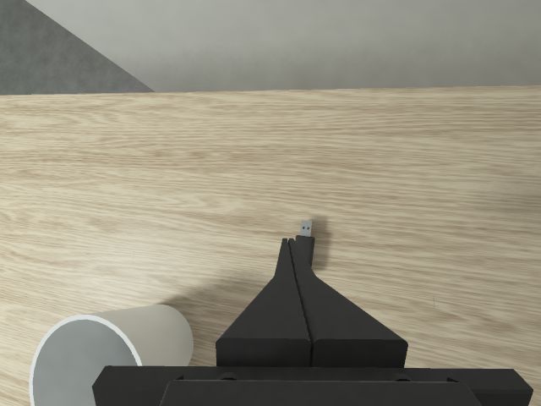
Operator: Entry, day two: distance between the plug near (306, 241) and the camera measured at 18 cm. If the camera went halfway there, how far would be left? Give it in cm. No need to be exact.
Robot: 9
